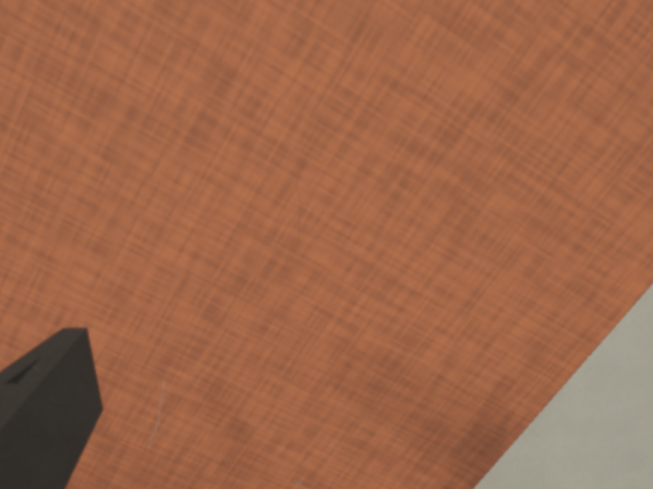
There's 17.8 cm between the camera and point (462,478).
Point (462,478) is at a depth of 17.8 cm.
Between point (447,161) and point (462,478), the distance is 9.6 cm.
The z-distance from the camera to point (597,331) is 16.2 cm.
